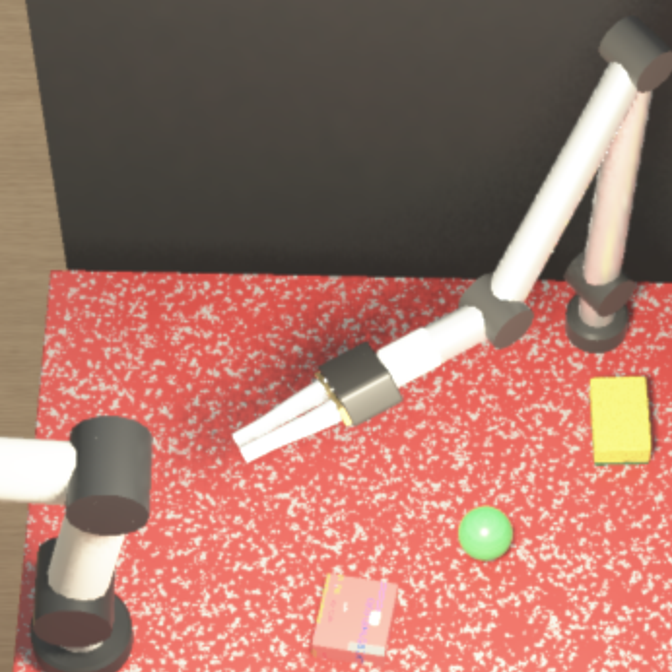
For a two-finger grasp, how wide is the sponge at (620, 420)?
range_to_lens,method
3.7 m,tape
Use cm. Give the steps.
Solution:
Distance from the camera = 370.0 cm, as given
Opposite edges: (591, 423), (647, 419)
Apparent size = sqrt((647 - 591)^2 + (423 - 419)^2) = 56 px
Focal length: about 3470 px
Physical size = distance from the camera * apparent size / focal length = 370.0 * 56 / 3470 = 6.0 cm
